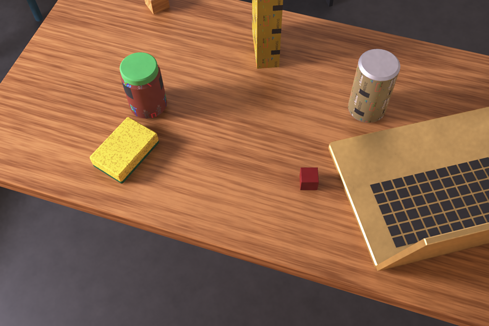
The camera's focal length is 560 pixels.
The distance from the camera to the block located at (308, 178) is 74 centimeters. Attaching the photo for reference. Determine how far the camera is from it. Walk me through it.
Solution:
Depth = 74.0 cm (from the question)
So the depth is 74.0 cm.
